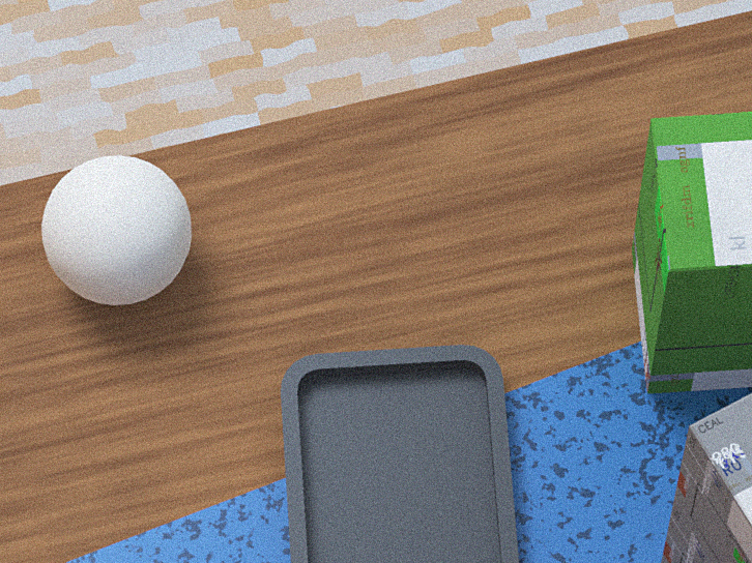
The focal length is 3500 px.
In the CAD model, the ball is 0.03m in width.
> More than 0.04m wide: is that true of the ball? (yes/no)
No
